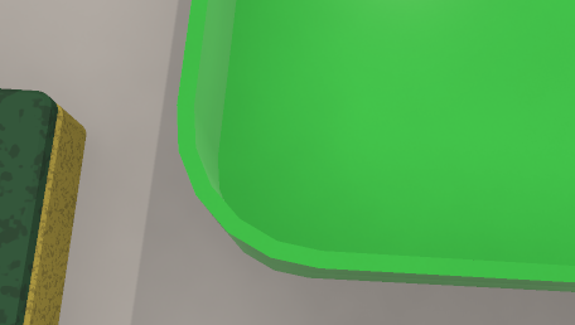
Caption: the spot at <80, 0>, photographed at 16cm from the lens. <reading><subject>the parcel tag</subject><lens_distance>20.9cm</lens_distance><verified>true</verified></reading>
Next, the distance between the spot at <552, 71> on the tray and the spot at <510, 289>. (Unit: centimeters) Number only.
6.4
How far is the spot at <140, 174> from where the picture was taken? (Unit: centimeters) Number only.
14.9
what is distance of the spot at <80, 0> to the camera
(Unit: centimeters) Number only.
16
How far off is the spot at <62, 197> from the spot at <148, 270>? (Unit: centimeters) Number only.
2.6
